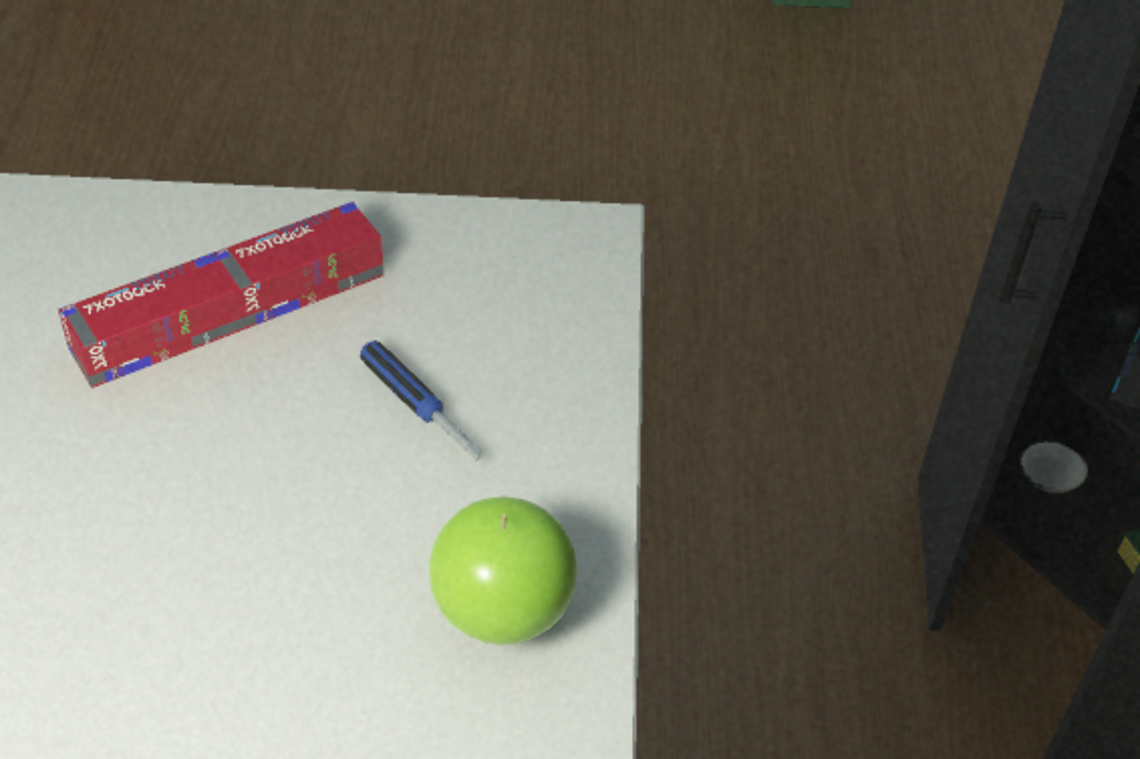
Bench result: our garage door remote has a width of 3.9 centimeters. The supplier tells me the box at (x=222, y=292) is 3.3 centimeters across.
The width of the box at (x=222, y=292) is 3.3 centimeters.
